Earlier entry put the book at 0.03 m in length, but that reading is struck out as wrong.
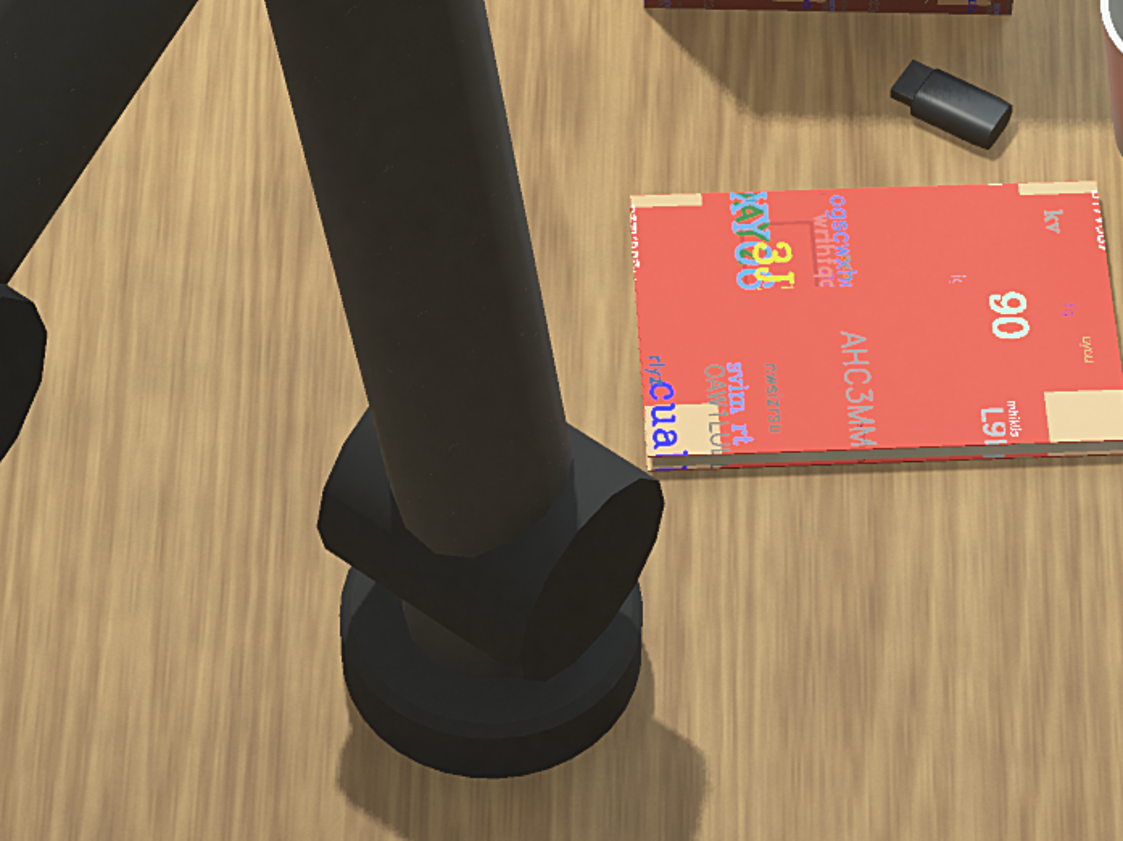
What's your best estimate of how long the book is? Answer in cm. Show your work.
Distance: about 214.9 cm
Endpoints: (639, 333), (1114, 316)
Size in pixels = sqrt((1114 - 639)^2 + (333 - 316)^2) = 475 px
Focal length: about 5560 px
True size = distance * size in pixels / focal length = 214.9 * 475 / 5560 = 18.4 cm
